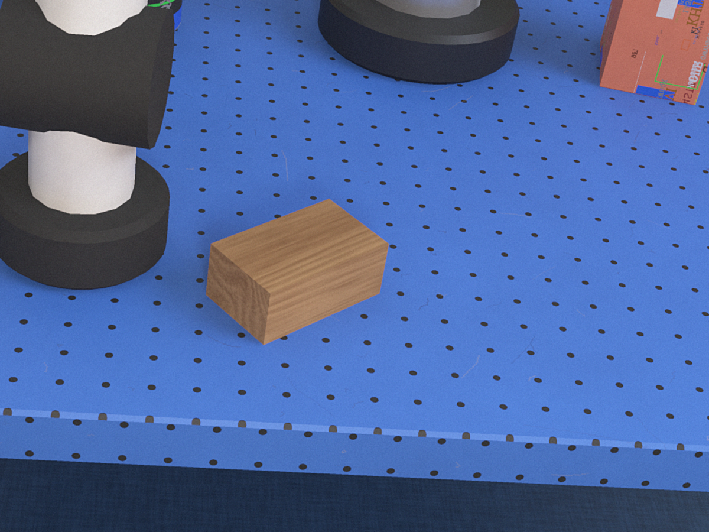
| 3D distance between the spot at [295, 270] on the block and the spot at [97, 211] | 10 cm |
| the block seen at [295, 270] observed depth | 66.7 cm |
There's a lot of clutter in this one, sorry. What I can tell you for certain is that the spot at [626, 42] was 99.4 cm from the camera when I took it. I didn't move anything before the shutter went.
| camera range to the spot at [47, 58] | 68.1 cm |
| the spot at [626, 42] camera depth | 99.4 cm |
